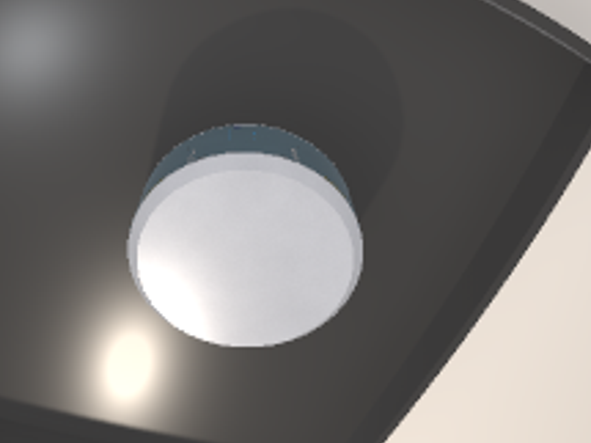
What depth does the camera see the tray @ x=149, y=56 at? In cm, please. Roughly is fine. about 18 cm
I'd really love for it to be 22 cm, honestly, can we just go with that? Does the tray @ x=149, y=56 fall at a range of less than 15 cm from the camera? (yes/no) no
